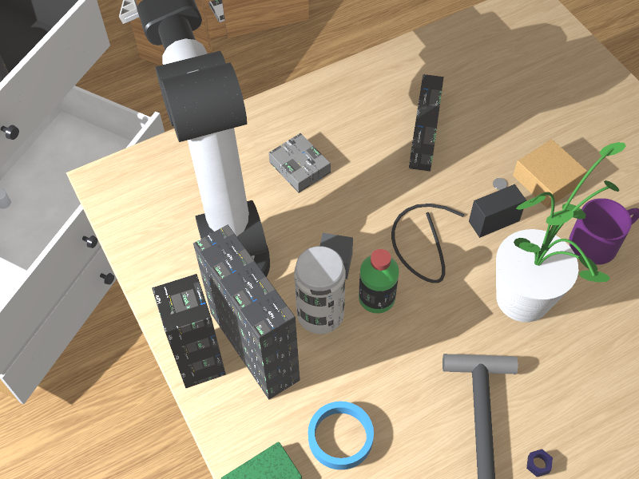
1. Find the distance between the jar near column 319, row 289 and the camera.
1.23 m
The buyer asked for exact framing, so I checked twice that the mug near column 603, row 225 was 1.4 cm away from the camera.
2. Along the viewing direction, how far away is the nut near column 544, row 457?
1.23 m
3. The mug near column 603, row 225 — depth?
I think there's been a mix-up: it looks like 1.45 m, not 1.4 cm.
